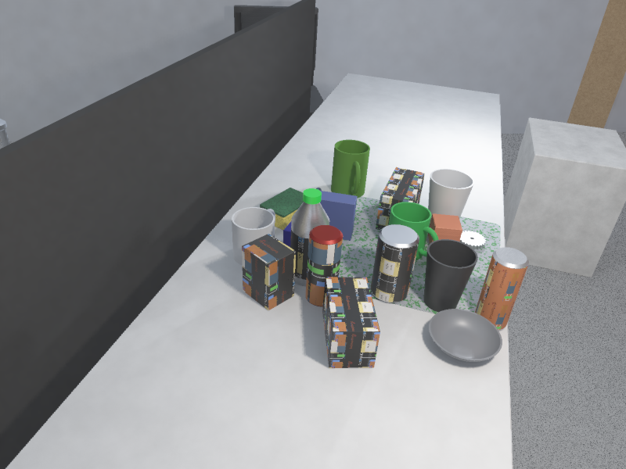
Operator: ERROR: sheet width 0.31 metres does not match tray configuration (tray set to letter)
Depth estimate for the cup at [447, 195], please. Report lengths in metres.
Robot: about 1.023 metres
